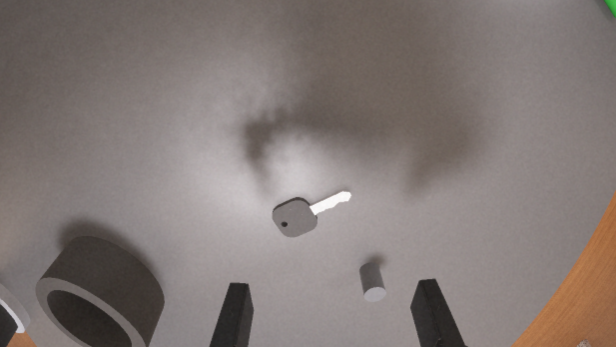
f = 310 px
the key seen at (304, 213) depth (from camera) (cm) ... 18
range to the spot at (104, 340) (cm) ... 19.9
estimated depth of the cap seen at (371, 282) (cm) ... 18.7
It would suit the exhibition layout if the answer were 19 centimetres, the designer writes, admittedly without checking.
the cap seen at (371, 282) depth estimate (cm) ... 18.7
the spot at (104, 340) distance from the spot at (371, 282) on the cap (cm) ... 22.5
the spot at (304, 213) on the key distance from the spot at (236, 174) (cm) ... 4.5
